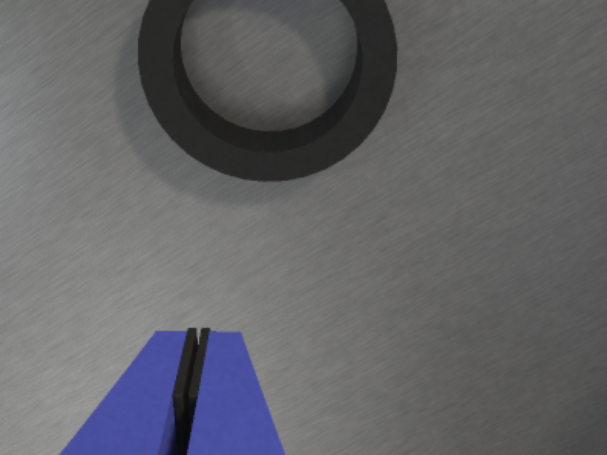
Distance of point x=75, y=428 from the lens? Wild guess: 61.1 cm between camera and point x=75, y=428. 40.8 cm
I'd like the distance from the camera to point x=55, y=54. 30 cm
